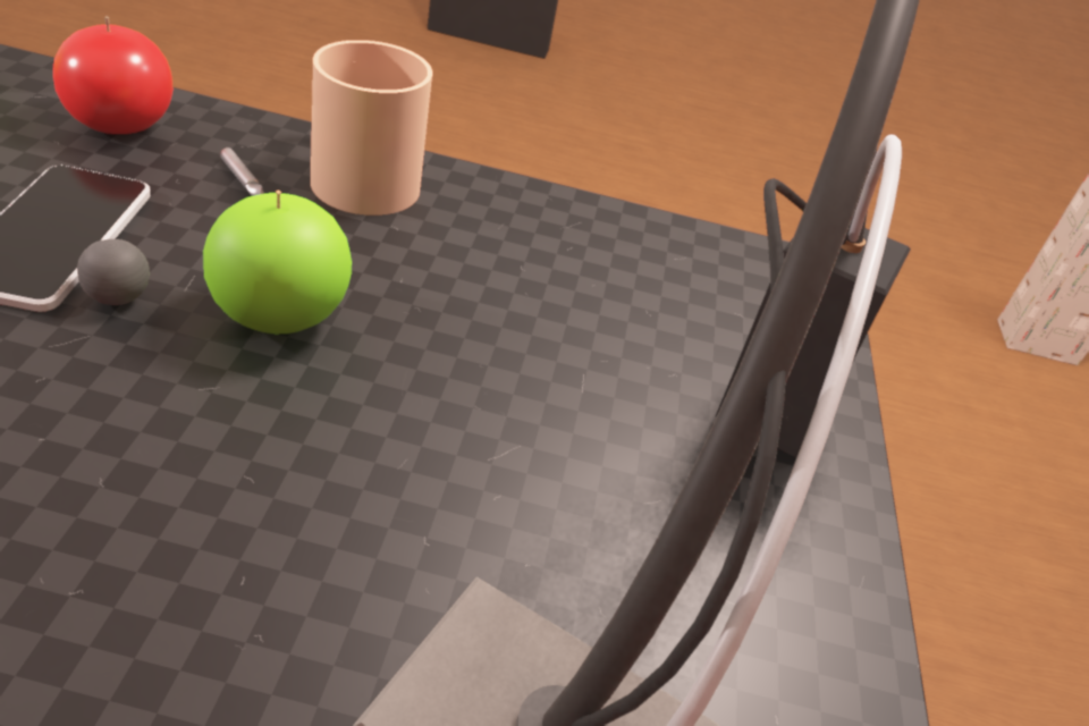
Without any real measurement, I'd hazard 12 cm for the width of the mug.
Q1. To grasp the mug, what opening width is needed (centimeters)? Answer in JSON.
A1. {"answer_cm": 7.7}

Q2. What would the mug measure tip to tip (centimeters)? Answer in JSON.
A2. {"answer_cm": 12.3}

